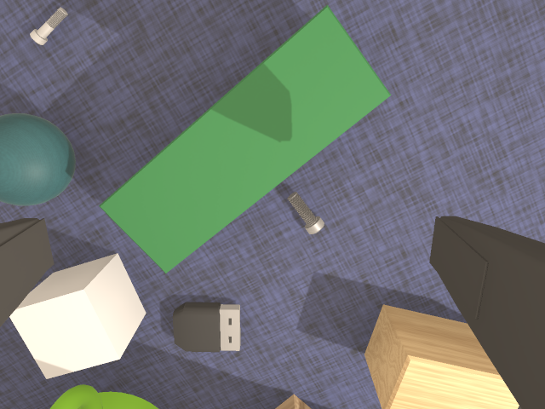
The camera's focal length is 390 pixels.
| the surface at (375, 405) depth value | 232 mm |
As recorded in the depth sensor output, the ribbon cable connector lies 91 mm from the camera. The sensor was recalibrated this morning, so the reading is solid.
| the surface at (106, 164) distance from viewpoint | 190 mm |
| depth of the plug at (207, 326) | 205 mm |
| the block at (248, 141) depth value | 146 mm |
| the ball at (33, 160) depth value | 155 mm |
